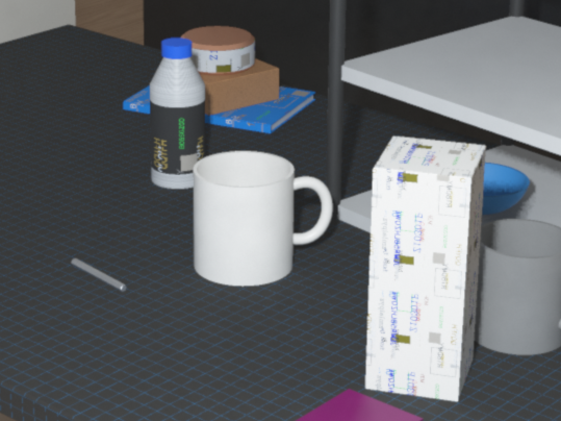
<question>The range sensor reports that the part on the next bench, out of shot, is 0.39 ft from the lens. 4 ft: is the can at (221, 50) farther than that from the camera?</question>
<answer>yep</answer>
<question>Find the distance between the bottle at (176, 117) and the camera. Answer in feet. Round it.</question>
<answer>5 ft</answer>
